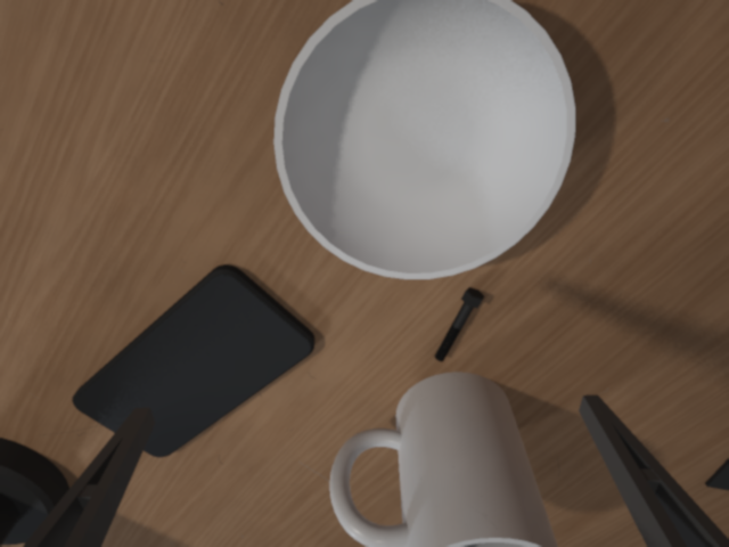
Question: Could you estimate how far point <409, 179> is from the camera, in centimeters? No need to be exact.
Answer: 21

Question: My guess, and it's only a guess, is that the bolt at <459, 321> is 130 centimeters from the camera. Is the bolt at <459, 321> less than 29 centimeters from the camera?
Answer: yes

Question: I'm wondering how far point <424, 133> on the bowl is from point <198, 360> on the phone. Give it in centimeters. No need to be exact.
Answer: 17

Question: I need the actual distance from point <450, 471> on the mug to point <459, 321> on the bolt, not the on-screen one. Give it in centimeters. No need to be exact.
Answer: 7

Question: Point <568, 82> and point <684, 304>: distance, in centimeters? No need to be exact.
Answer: 15

